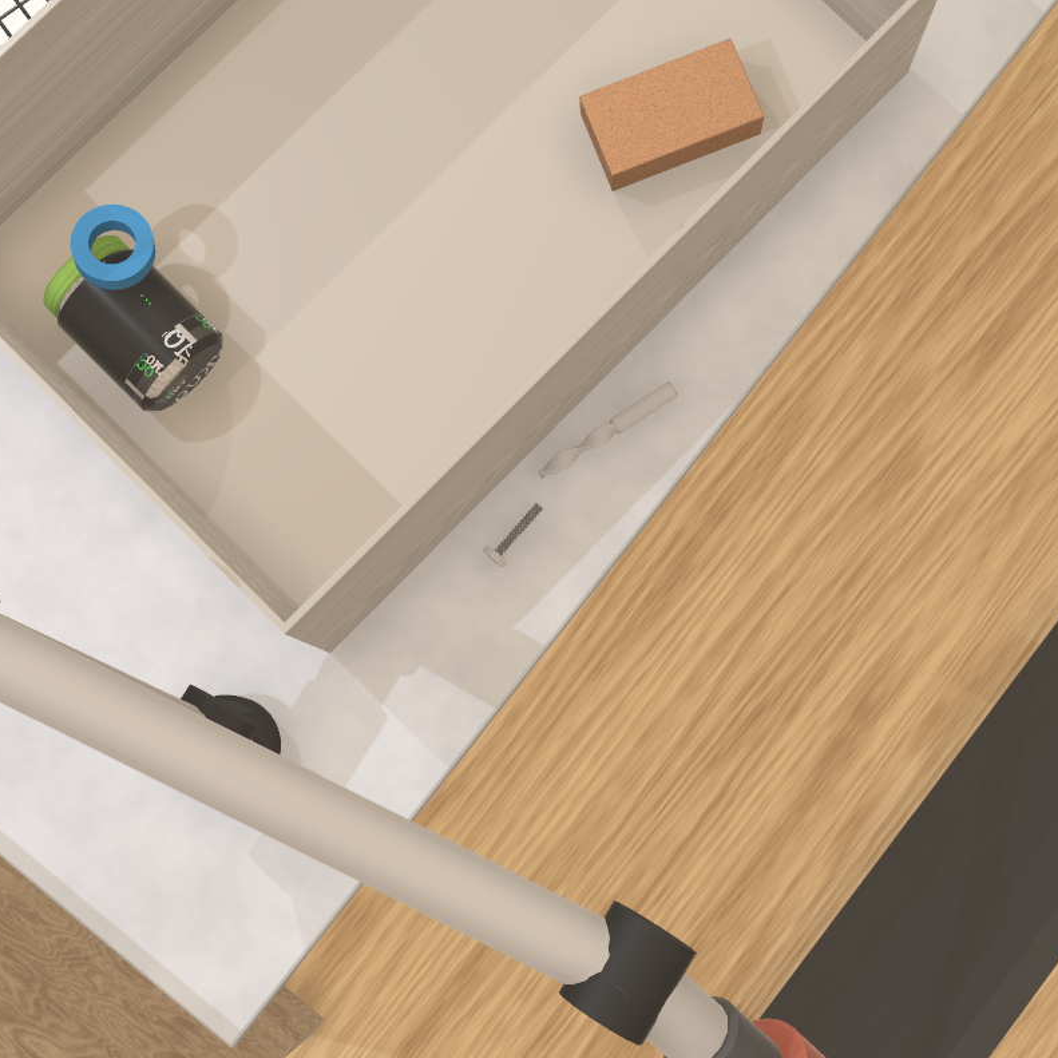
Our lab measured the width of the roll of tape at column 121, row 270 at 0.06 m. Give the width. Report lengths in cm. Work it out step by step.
Physical size ~ 6.0 cm (your figure)
No estimate is needed, so the answer is 6.0 cm.
